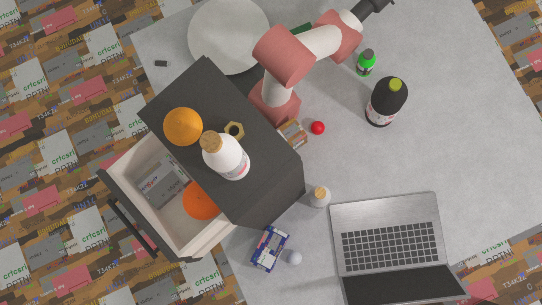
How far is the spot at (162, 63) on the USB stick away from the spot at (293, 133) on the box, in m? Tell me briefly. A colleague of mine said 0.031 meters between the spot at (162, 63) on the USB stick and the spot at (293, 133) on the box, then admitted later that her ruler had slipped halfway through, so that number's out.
About 0.498 meters.
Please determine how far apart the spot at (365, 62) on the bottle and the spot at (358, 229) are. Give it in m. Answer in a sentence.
It's about 0.482 meters.
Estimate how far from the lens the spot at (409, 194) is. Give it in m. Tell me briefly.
1.558 meters or so.
